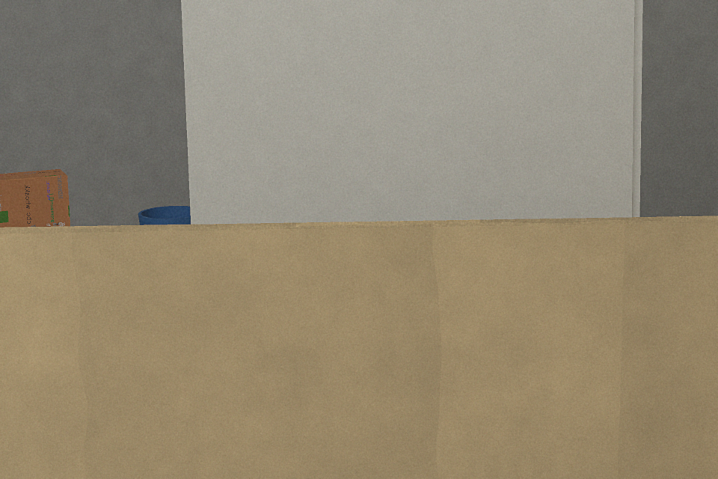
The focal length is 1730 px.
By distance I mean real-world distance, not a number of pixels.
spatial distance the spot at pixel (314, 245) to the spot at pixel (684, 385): 26.1 centimetres
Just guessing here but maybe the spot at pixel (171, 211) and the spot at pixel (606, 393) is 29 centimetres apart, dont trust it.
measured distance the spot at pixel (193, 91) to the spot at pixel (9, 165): 295.5 centimetres
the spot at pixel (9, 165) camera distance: 442.8 centimetres
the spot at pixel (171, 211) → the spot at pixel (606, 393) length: 79.9 centimetres
